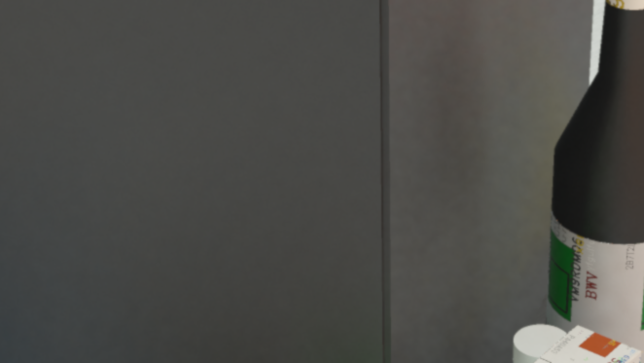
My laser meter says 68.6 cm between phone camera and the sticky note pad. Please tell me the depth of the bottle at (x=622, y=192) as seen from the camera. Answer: Roughly 104.5 cm.
